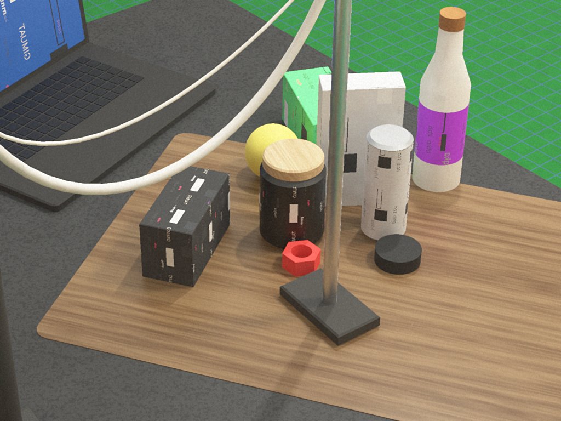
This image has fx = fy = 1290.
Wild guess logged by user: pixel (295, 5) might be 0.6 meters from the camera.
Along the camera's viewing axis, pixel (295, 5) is 3.8 meters out.
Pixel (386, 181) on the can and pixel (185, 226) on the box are 0.2 meters apart.
